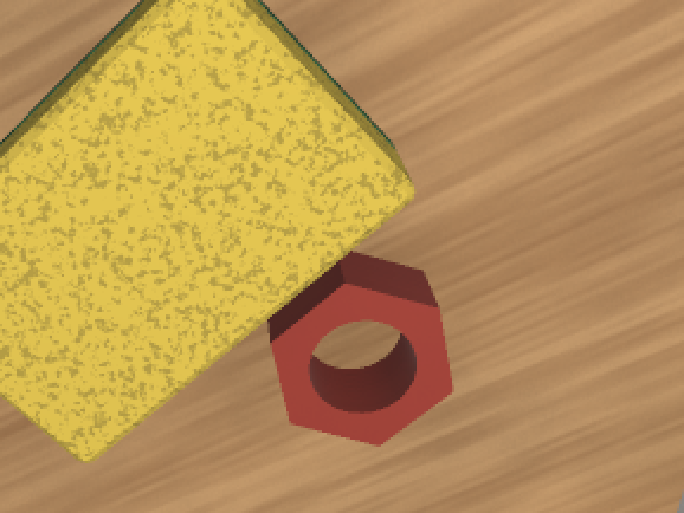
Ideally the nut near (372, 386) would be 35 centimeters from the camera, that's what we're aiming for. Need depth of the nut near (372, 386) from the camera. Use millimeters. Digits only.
258
